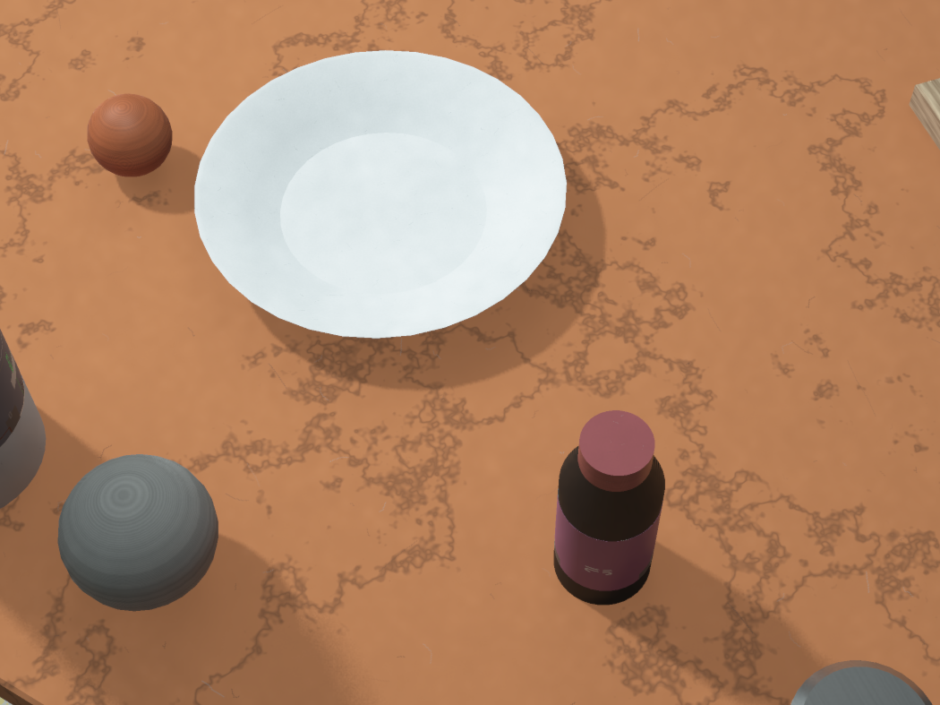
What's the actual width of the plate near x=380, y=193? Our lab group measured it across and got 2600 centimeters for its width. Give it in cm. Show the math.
2600 centimeters can't be right, so I'll go by the picture.
Distance ≈ 78.9 cm
Edges: (195, 183), (564, 205)
Apparent span = √((564 − 195)² + (205 − 183)²) = 370 px
Focal length ≈ 1560 px
Actual span = distance × apparent span / focal length = 78.9 × 370 / 1560 = 18.7 cm
